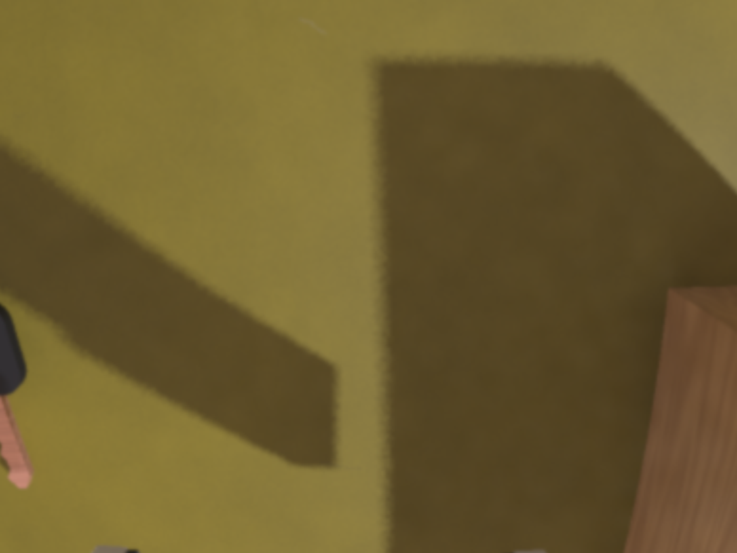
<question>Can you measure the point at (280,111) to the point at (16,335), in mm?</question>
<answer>70 mm.</answer>
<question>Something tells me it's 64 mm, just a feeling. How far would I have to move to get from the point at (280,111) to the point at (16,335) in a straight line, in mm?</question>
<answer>70 mm.</answer>
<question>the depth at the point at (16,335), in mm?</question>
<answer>121 mm.</answer>
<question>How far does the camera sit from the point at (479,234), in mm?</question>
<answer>123 mm.</answer>
